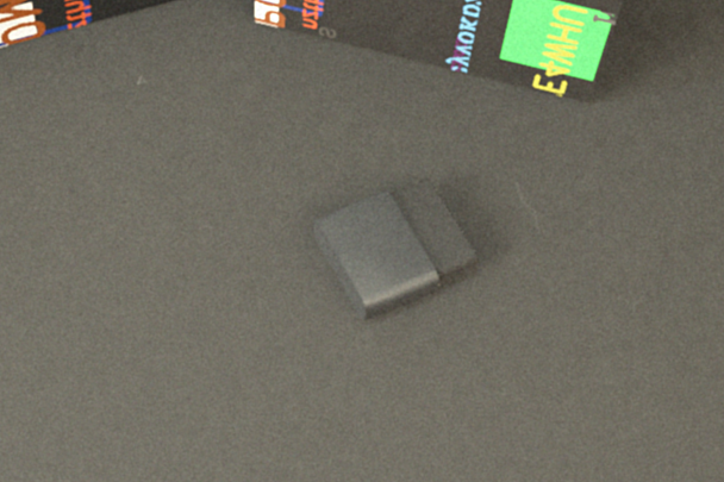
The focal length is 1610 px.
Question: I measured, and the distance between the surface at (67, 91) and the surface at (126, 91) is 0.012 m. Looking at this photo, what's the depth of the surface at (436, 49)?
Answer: approx. 0.328 m

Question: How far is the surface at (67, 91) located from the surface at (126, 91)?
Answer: 0.012 m

